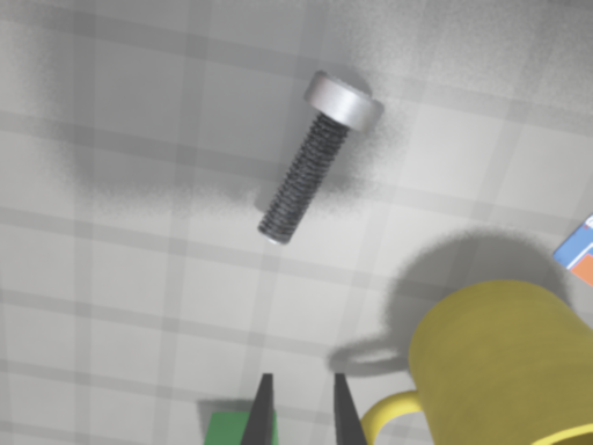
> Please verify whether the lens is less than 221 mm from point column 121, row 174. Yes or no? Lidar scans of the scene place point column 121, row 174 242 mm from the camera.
No
